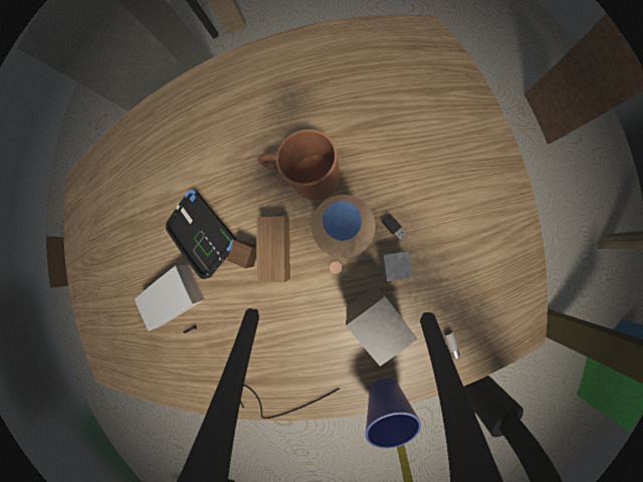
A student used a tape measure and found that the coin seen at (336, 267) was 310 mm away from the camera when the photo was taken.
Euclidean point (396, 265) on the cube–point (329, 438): 1533 mm
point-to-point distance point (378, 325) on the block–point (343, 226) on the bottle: 129 mm
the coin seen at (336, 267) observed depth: 310 mm
